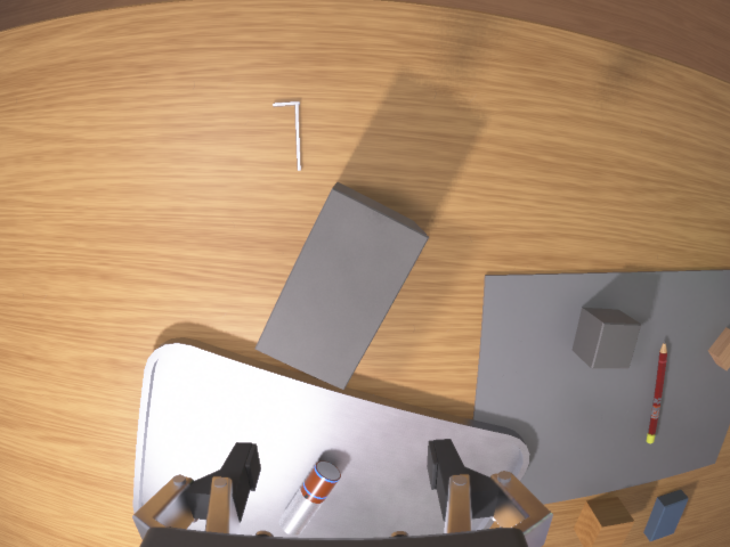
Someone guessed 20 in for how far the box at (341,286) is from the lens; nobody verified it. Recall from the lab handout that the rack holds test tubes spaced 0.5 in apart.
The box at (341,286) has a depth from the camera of 9 in.
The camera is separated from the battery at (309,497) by 12 in.
